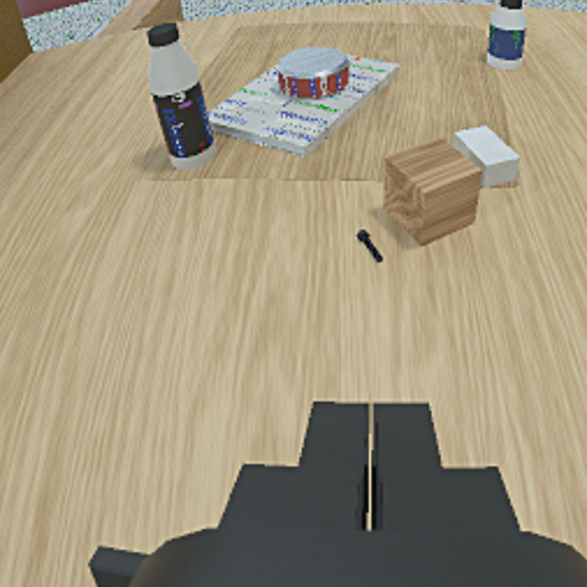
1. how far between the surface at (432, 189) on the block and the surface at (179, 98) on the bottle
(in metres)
About 0.261 m.
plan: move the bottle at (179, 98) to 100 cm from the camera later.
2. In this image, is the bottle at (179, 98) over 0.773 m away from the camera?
Nope.
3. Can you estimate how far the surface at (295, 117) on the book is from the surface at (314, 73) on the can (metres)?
About 0.056 m.
